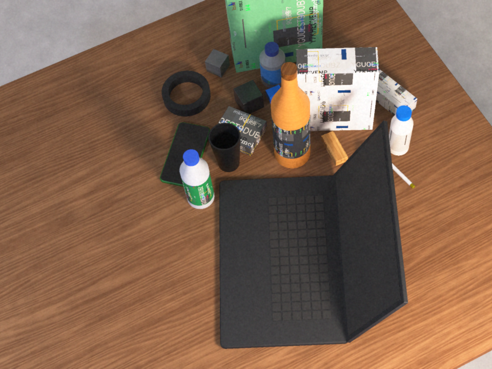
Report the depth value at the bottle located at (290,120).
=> 164 cm
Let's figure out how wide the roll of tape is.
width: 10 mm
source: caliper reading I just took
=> I think there's been a mix-up: it looks like 10 cm, not 10 mm.
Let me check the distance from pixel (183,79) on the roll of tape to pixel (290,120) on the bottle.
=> 37 cm
